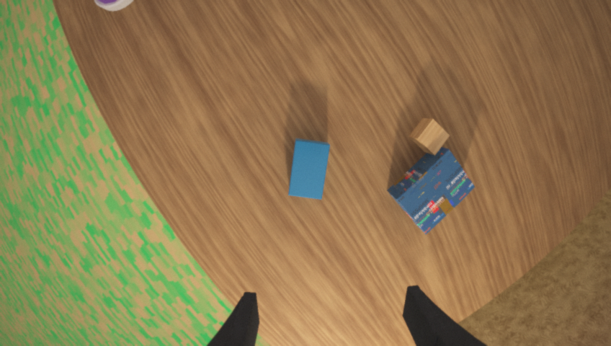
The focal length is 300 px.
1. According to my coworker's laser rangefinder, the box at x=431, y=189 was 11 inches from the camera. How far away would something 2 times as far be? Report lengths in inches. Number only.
22
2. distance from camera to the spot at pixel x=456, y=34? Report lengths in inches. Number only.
11.1
